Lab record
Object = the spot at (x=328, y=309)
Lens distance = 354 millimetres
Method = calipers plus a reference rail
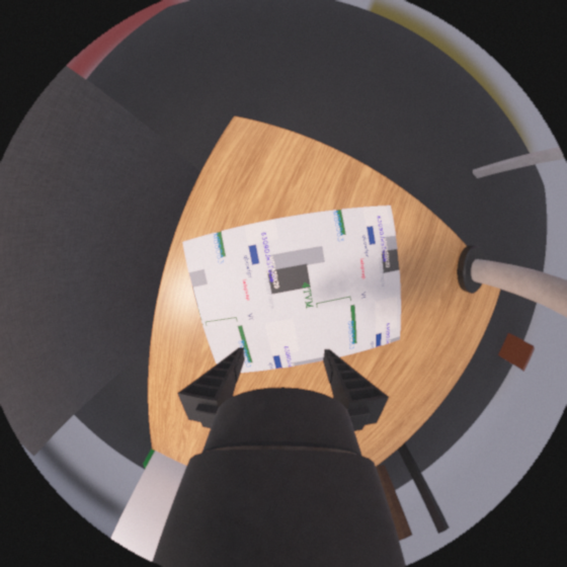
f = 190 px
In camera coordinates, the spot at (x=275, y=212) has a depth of 322 millimetres.
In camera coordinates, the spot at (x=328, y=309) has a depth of 354 millimetres.
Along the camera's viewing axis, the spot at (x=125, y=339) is 775 millimetres out.
